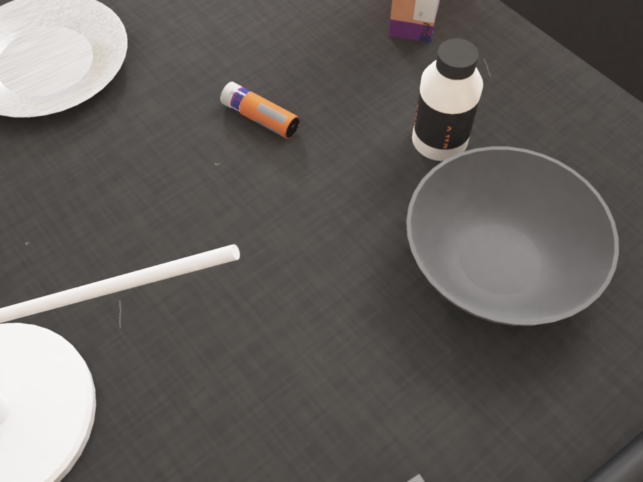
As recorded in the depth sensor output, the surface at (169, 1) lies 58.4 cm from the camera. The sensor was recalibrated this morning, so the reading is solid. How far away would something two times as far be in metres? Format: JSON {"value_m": 1.168}
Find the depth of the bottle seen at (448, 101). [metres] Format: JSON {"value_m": 0.451}
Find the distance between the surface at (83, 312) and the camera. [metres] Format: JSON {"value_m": 0.442}
